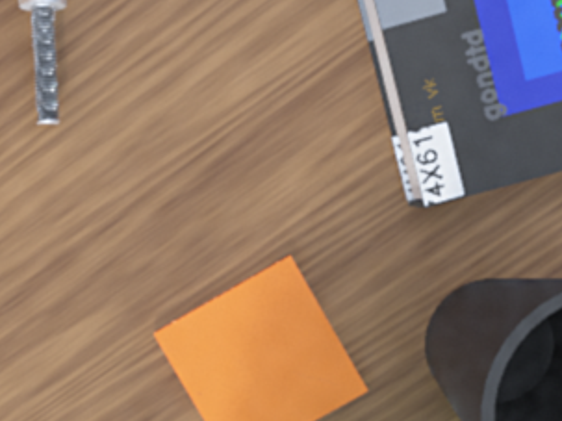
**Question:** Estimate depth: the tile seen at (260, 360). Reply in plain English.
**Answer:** The camera is separated from the tile seen at (260, 360) by 29.3 centimeters.

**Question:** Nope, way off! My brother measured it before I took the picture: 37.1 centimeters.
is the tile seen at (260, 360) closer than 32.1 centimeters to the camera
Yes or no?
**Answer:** No.

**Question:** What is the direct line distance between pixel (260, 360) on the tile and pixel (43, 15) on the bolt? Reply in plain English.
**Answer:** The segment joining pixel (260, 360) on the tile and pixel (43, 15) on the bolt has a length of 17.3 centimeters.

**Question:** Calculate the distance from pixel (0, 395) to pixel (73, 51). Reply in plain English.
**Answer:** Measured point to point, pixel (0, 395) and pixel (73, 51) are 15.6 centimeters apart.

